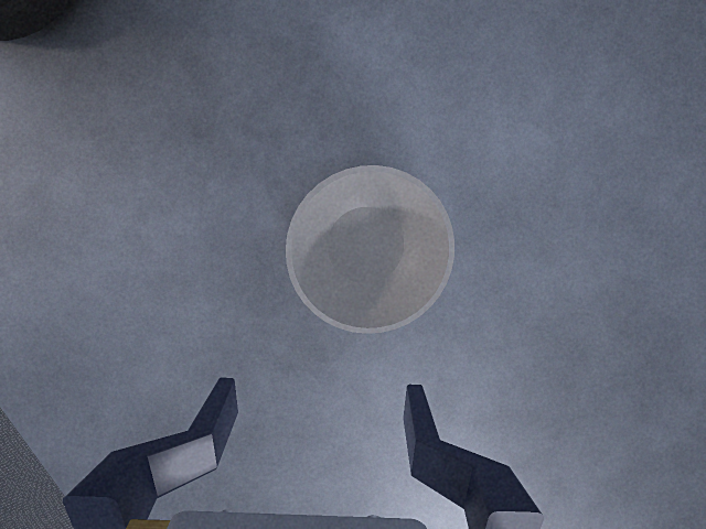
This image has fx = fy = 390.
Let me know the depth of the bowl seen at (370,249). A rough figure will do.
Close to 22 cm.
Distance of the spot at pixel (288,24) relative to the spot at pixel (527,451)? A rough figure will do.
The distance is about 30 cm.
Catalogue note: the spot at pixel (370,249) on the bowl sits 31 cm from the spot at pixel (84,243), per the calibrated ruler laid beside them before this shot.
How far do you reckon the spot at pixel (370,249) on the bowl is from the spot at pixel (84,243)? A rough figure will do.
Straight line: 31 cm.
